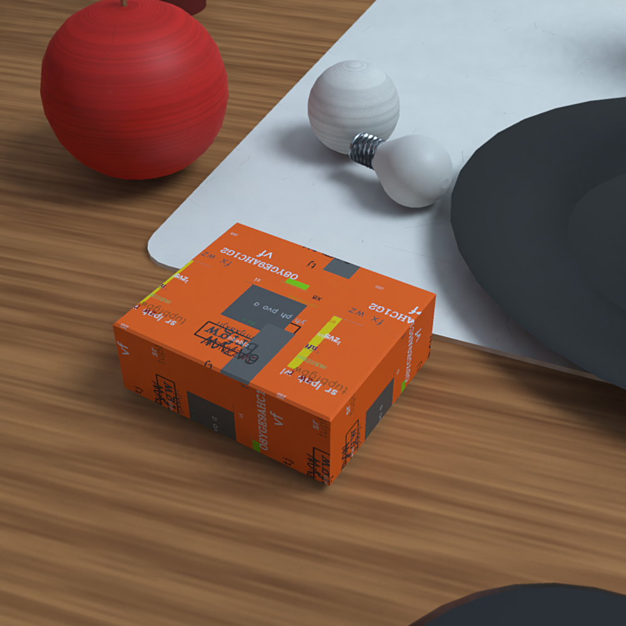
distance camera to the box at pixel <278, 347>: 27.9 centimeters
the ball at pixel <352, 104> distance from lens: 39.8 centimeters
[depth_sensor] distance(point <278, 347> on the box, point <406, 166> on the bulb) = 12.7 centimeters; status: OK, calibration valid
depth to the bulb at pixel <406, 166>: 37.2 centimeters
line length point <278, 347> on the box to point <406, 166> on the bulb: 12.7 centimeters
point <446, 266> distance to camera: 36 centimeters
